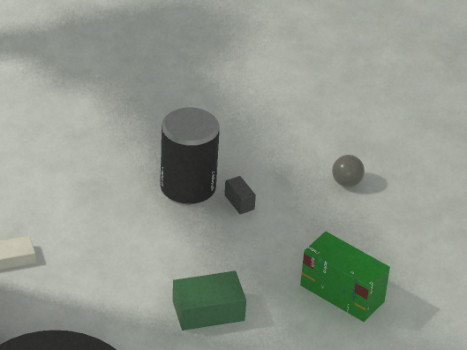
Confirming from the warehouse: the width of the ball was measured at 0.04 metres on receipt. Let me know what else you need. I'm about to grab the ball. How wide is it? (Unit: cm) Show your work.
Physical size ≈ 4.0 cm (your figure)
So the width is 4.0 cm.
